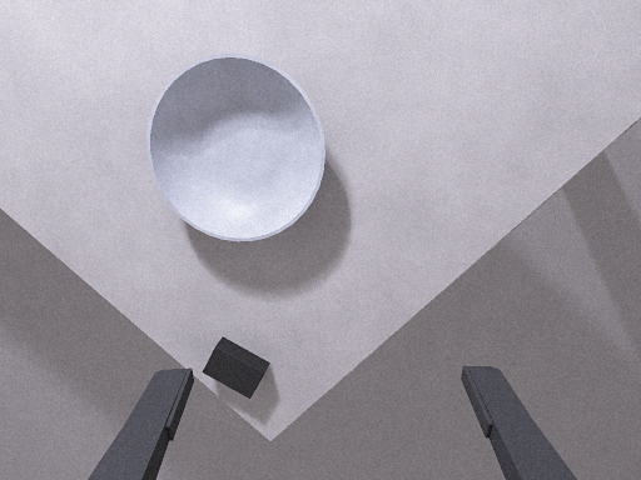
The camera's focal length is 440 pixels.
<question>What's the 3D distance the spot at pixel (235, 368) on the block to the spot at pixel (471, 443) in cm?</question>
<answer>95cm</answer>
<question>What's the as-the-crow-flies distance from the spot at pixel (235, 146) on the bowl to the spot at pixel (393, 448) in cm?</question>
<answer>106cm</answer>
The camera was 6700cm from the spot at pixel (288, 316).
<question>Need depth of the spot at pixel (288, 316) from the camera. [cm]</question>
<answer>6700cm can't be right. It looks like about 43cm.</answer>
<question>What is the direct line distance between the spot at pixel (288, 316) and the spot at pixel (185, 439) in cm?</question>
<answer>105cm</answer>
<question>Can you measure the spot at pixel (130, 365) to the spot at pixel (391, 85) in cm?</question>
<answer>116cm</answer>
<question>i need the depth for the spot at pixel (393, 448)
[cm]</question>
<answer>118cm</answer>
